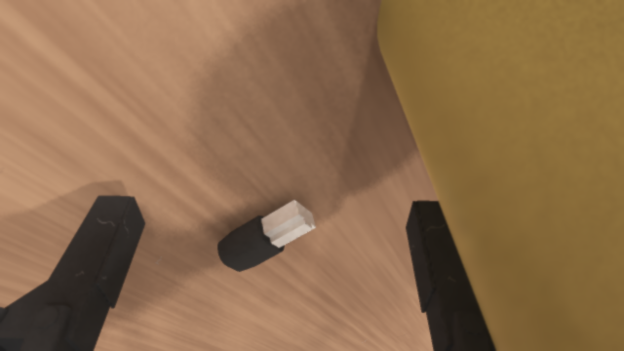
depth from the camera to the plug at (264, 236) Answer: 147mm
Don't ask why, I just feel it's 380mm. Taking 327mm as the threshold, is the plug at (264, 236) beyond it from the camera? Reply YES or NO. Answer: NO
